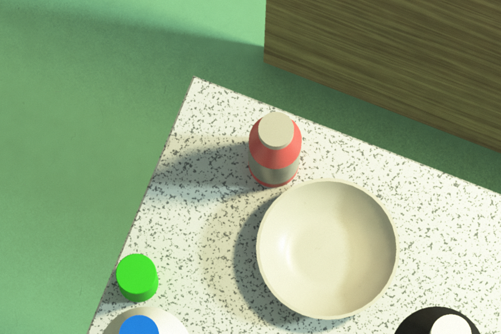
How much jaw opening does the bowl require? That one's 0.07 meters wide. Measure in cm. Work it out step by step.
Actual span ~ 7.0 cm (given)
Answer: 7.0 cm
